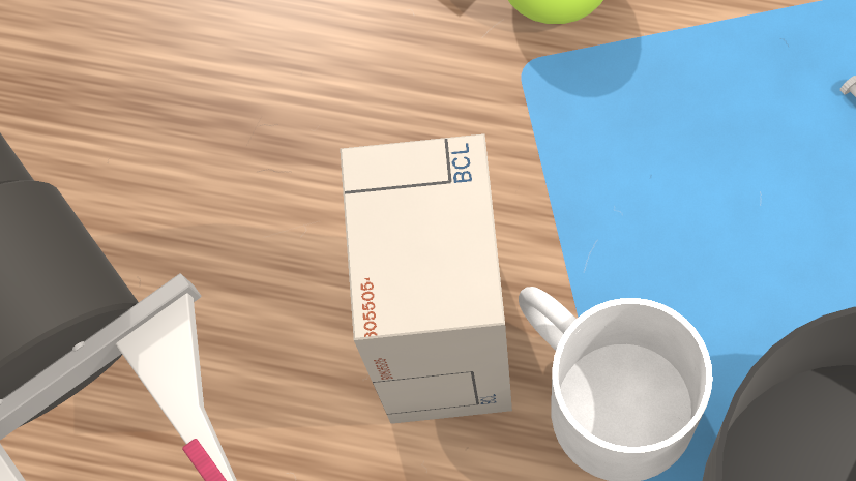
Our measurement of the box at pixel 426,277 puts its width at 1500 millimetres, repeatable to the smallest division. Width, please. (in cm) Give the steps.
1500 millimetres can't be right, so I'll go by the picture.
Distance from the camera: about 62.1 cm
Opposite edges: (350, 287), (498, 272)
Size in pixels = sqrt((498 - 350)^2 + (287 - 272)^2) = 149 px
Focal length: about 1440 px
Real size = distance from the camera * size in pixels / focal length = 62.1 * 149 / 1440 = 6.4 cm
